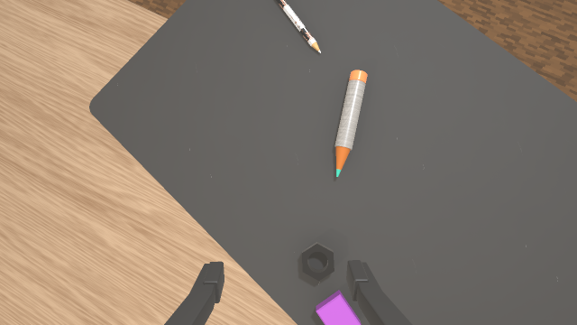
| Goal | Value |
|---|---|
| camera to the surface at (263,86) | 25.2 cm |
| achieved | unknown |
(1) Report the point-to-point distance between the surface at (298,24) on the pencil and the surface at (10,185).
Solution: 39.7 cm
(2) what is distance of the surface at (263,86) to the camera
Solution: 37.5 cm
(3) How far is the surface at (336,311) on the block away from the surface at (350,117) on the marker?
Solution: 19.5 cm
